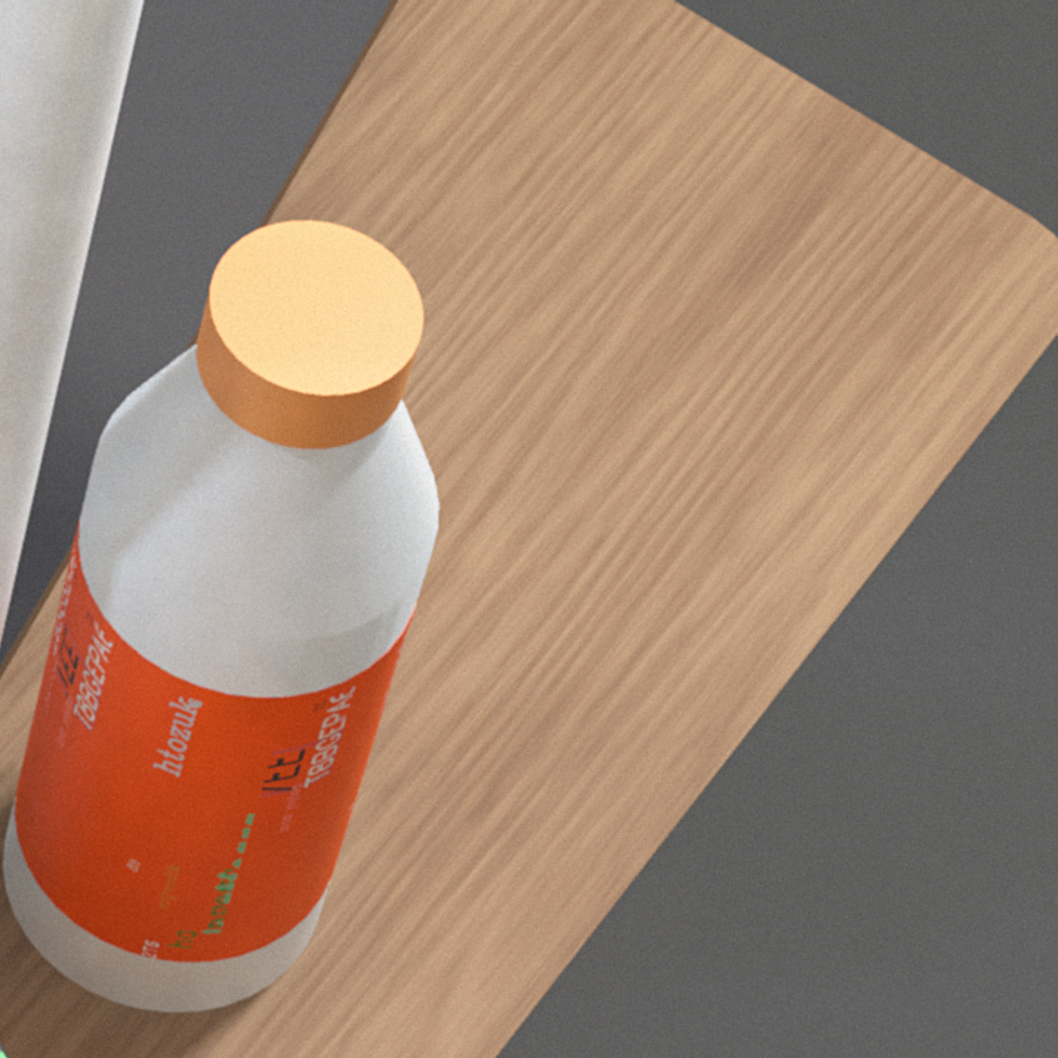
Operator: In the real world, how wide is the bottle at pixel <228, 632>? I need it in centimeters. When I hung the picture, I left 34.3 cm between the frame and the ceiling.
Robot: roughly 5 centimetres
